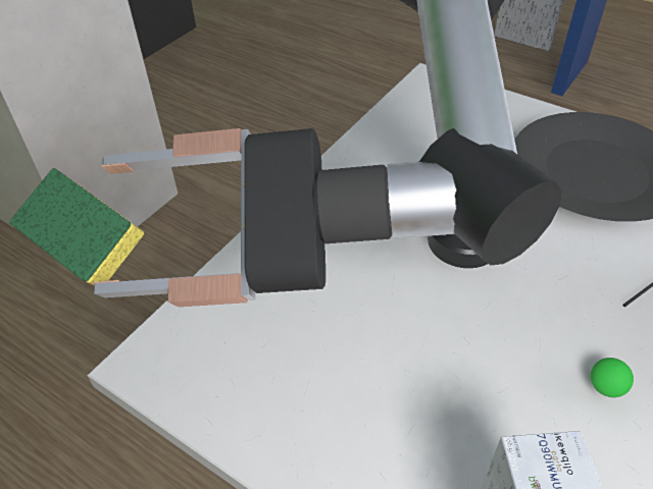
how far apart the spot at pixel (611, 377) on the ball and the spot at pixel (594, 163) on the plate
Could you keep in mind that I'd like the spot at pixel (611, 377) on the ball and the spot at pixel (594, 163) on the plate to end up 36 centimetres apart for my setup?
Approximately 41 centimetres
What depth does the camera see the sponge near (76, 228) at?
Approximately 49 centimetres
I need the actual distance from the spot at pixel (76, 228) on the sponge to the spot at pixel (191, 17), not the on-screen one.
Approximately 247.2 centimetres
